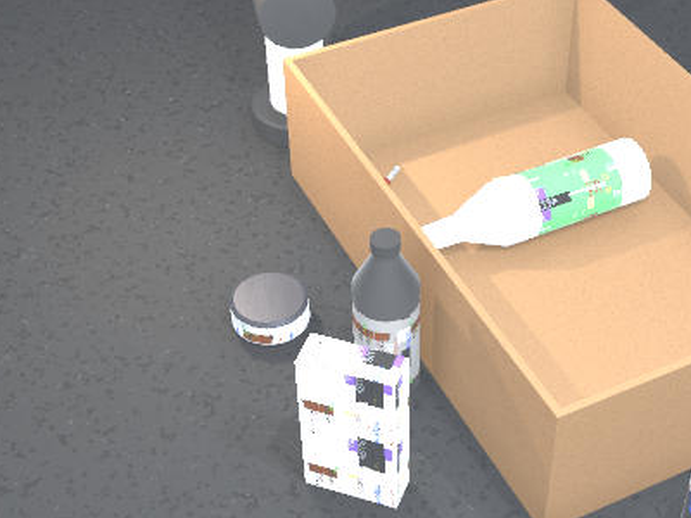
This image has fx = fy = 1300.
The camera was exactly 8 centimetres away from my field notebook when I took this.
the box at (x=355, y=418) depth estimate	117 centimetres
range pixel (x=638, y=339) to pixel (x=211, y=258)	49 centimetres
